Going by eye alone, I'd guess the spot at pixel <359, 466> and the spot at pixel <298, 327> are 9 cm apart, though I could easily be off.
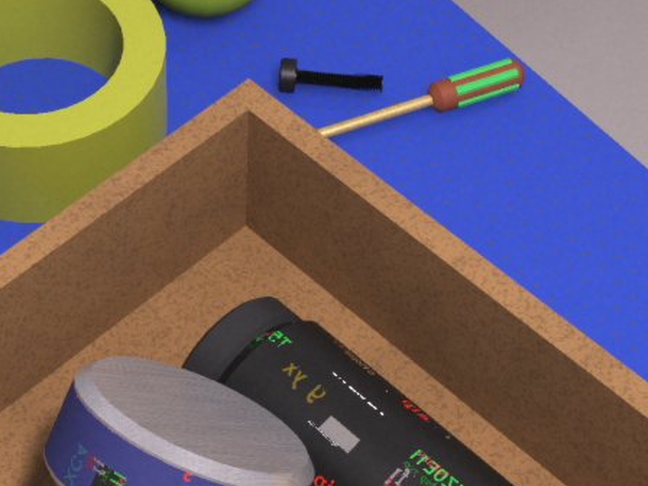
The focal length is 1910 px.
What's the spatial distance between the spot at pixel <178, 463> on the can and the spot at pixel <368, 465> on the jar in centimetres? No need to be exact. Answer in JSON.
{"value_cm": 9}
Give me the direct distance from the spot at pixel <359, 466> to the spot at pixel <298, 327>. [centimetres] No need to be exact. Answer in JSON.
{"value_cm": 6}
